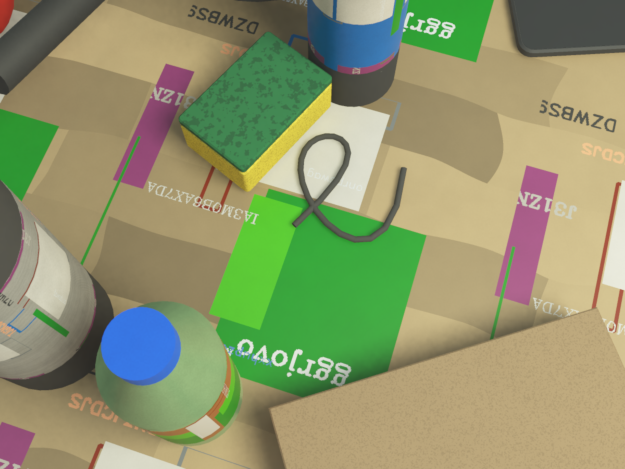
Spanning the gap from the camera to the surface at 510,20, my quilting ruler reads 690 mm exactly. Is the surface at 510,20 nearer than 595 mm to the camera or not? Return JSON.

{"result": false}

